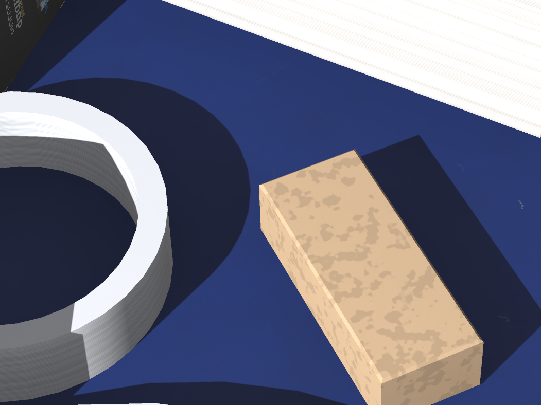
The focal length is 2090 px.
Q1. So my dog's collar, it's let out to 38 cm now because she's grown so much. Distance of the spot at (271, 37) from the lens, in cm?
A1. ~64.7 cm

